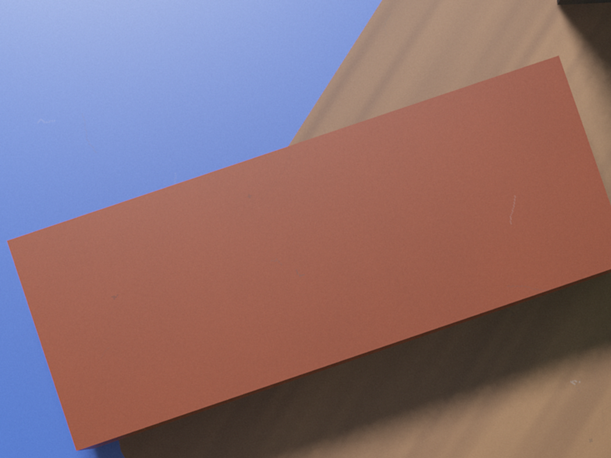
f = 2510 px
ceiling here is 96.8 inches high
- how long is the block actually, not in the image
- roughly 4.8 inches
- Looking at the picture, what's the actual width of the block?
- roughly 1.8 inches
